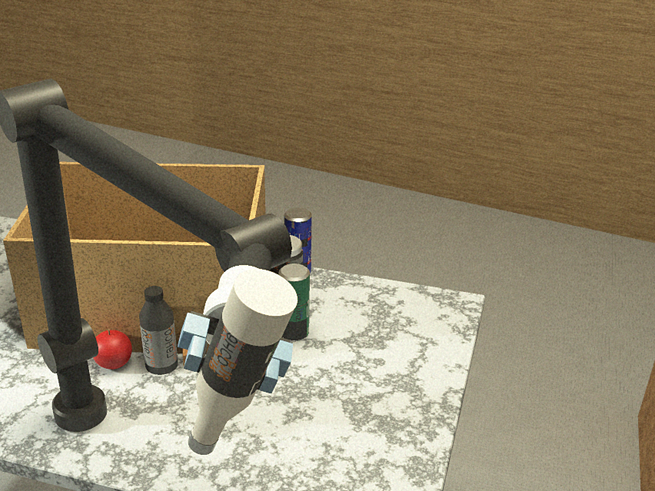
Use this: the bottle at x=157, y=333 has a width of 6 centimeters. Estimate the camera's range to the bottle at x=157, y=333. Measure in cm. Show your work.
Real size = 6.0 cm (from the question)
Edge pixels: (140, 332), (174, 328)
Size in pixels = √((174 − 140)² + (332 − 328)²) = 34 px
Focal length ≈ 840 px
Depth = focal length × real size ÷ size in pixels = 840 × 6.0 ÷ 34 = 148.2 cm
